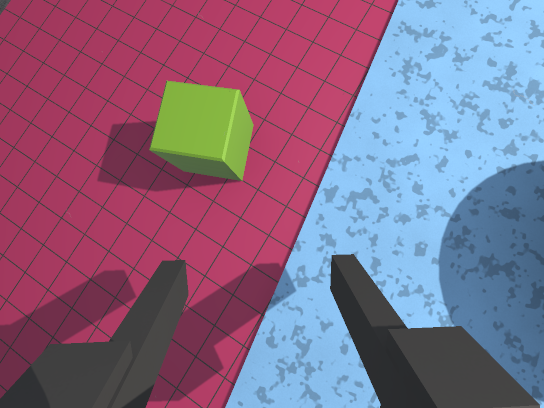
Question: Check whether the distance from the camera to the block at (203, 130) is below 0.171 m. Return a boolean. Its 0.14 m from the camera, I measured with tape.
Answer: True

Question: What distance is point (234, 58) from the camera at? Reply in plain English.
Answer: Seen from the camera, point (234, 58) lies at a depth of 0.194 m.

